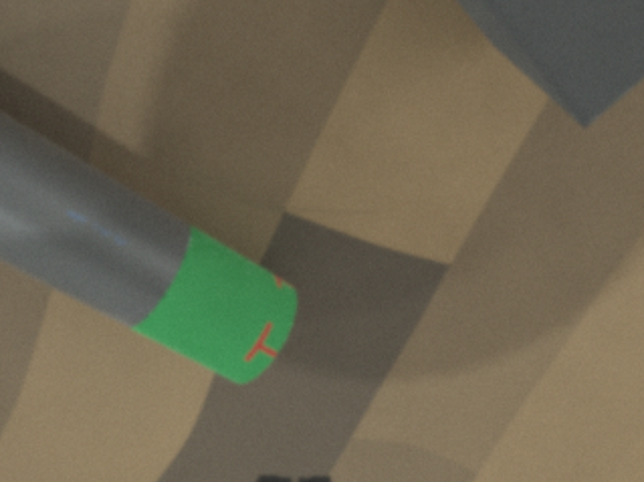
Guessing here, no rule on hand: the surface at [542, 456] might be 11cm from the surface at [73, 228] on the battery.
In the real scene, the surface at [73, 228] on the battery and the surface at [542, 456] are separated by 12.6cm, point to point.
